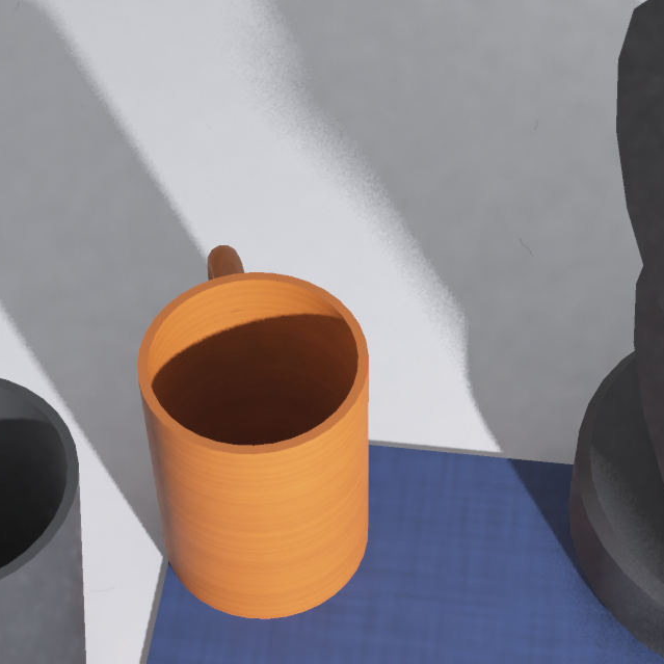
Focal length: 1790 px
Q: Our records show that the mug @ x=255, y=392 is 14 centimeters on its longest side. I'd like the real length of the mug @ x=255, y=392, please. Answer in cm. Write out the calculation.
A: Actual size ≈ 14.0 cm (your figure)
No estimate is needed, so the answer is 14.0 cm.
